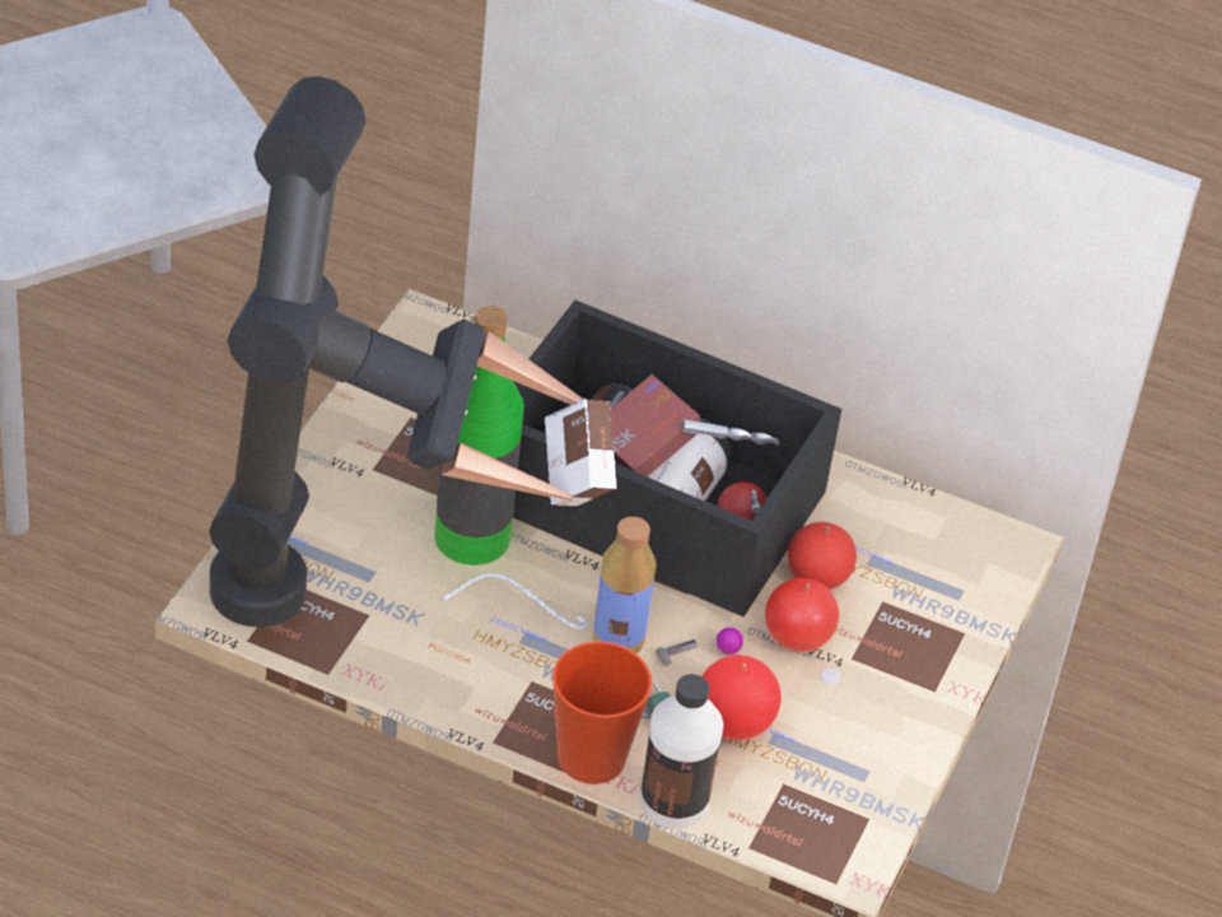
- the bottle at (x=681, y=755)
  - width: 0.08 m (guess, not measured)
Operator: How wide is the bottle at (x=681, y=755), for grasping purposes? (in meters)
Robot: 0.06 m
